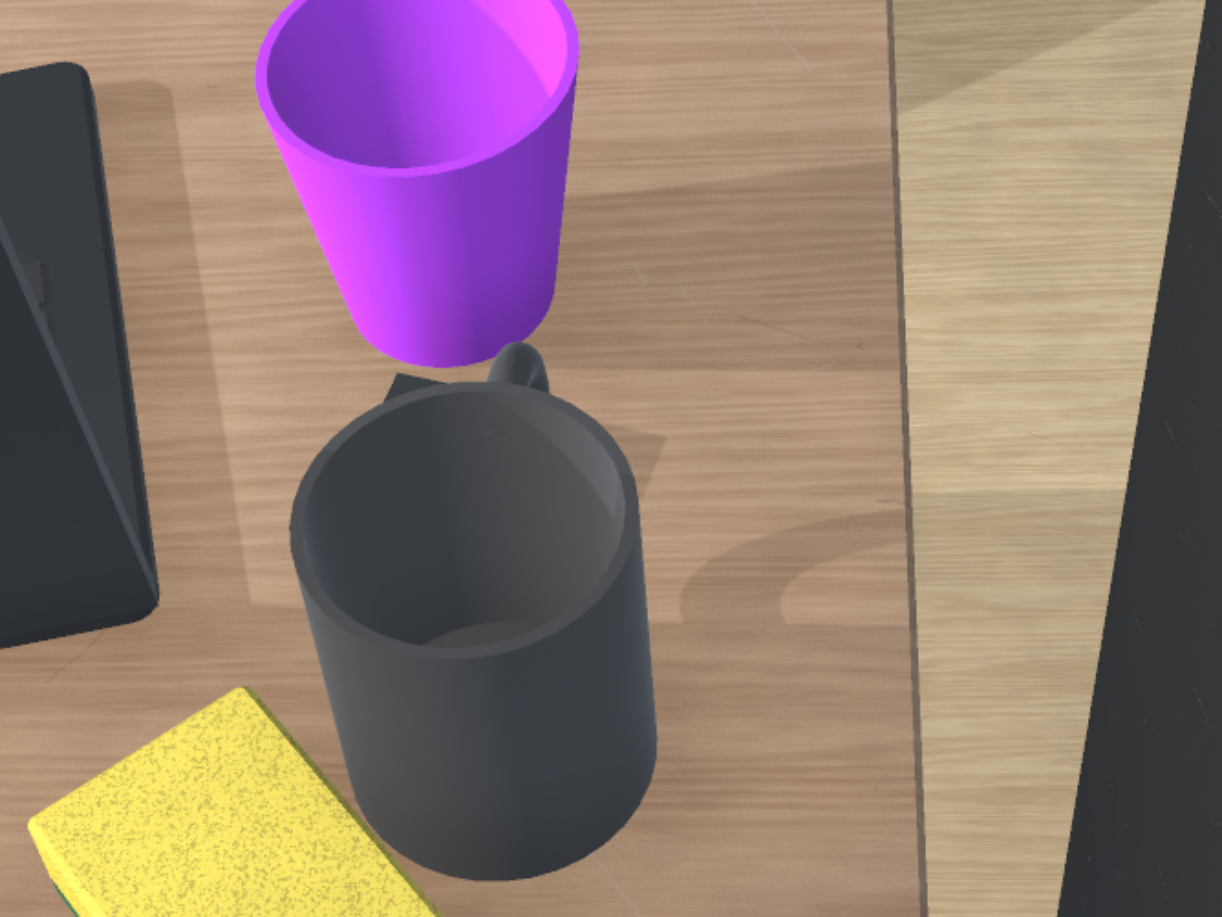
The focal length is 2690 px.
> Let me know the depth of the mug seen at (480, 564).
65.9cm
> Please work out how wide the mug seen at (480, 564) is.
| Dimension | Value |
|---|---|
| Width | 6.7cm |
6.7cm
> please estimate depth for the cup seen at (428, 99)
66.9cm
